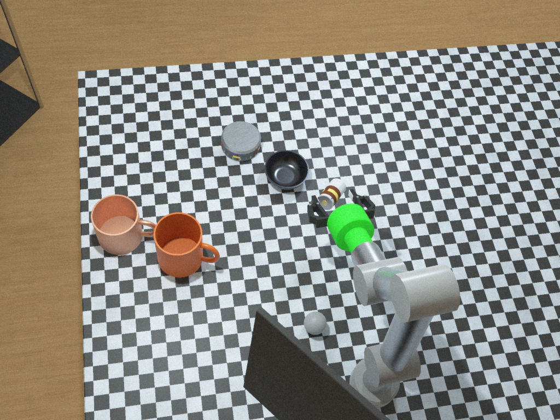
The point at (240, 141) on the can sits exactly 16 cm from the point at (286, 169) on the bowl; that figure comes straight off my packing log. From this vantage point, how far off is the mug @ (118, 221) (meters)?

The camera is separated from the mug @ (118, 221) by 1.811m.

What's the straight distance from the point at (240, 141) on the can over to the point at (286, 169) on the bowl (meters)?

The segment joining the point at (240, 141) on the can and the point at (286, 169) on the bowl has a length of 0.16m.

